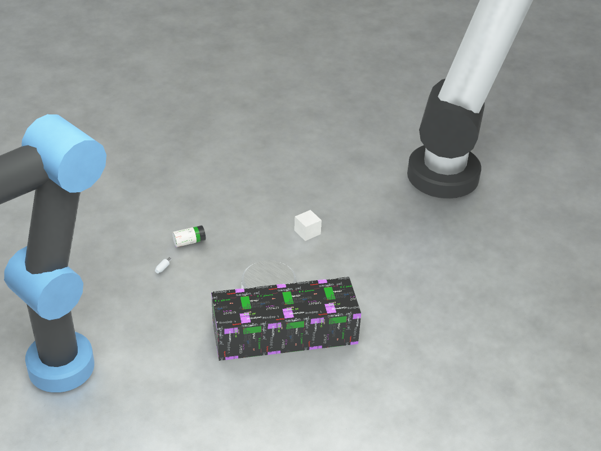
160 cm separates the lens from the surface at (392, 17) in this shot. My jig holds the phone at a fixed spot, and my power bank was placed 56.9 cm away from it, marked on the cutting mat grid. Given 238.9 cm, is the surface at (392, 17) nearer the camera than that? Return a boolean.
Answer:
true
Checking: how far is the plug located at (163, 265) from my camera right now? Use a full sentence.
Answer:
The range from the camera to the plug located at (163, 265) is 109.5 cm.
